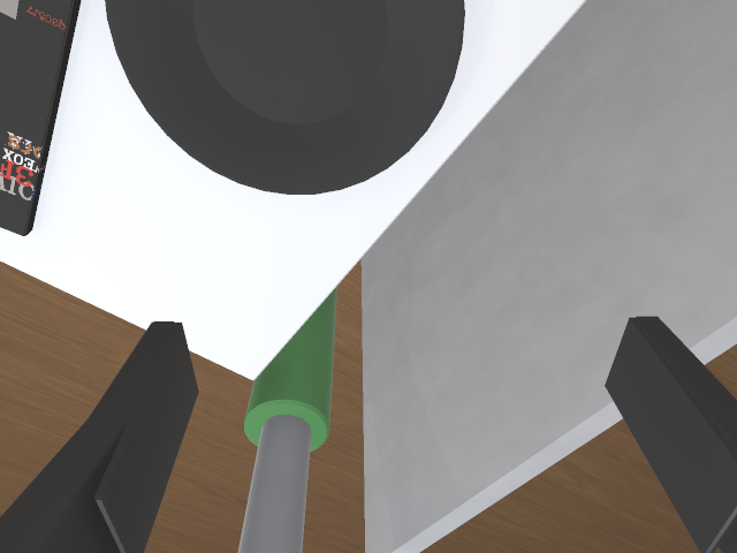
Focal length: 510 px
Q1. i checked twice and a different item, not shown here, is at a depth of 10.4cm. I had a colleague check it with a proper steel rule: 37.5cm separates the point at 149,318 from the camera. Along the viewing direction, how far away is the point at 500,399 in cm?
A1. The depth is 34.2 cm.

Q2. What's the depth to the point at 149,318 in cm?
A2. The depth is 37.5 cm.

